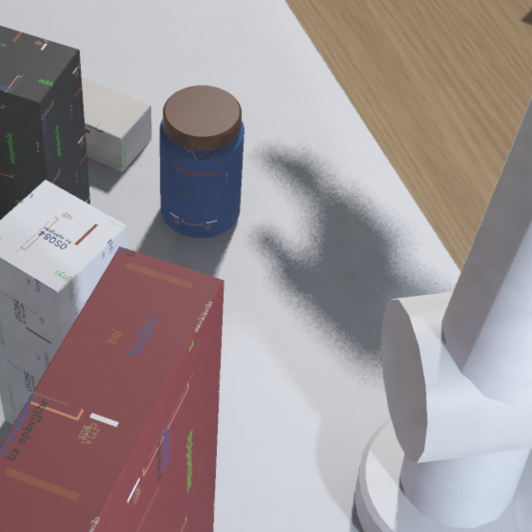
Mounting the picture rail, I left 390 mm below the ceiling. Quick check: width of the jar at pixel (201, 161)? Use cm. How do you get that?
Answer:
Depth ≈ 105.8 cm
Opposite edges: (160, 161), (242, 161)
Size in pixels = 242 - 160 = 82 px
Focal length ≈ 1380 px
Actual size = depth × size in pixels / focal length = 105.8 × 82 / 1380 = 6.3 cm
